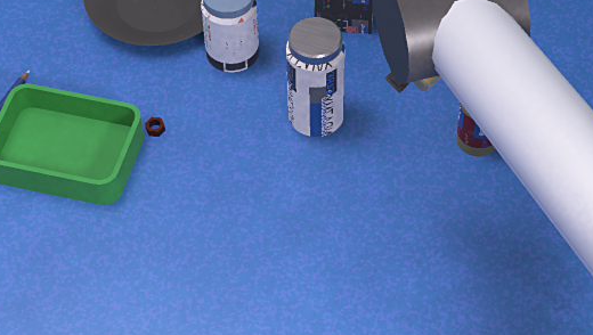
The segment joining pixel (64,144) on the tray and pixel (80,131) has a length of 2 cm.
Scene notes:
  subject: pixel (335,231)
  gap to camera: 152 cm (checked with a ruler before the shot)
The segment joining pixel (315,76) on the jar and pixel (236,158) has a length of 14 cm.
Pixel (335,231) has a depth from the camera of 152 cm.
